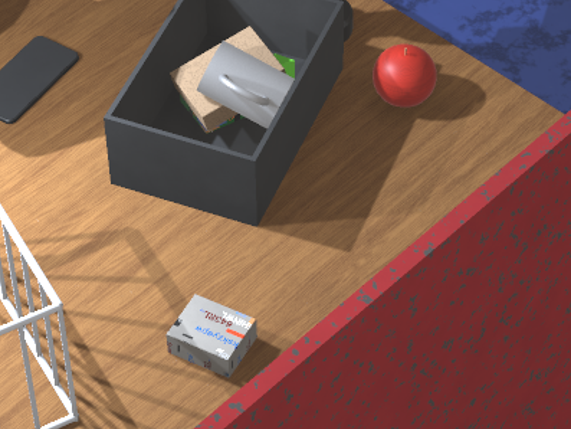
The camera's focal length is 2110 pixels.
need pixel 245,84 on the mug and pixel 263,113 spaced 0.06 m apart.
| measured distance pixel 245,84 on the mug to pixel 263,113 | 0.04 m |
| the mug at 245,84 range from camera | 2.61 m |
